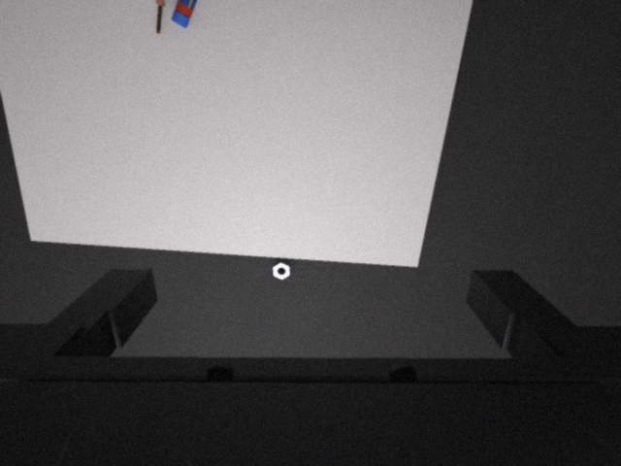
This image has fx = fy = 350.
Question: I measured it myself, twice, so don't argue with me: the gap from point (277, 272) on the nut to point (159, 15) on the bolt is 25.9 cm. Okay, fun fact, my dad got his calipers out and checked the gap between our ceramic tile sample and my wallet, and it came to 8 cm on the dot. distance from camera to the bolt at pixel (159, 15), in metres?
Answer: approx. 0.296 meters

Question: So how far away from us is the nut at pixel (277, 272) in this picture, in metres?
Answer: approx. 0.383 meters

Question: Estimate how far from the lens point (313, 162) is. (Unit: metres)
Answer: approx. 0.346 meters

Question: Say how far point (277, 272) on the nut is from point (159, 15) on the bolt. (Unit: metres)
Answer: 0.259 meters

